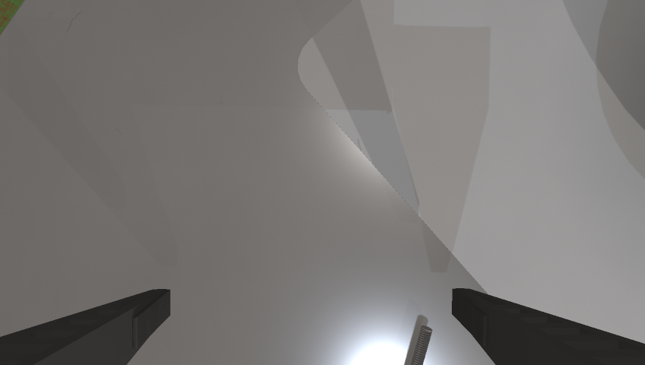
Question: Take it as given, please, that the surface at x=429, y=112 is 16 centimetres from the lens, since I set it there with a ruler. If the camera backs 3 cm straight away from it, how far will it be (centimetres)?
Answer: 19

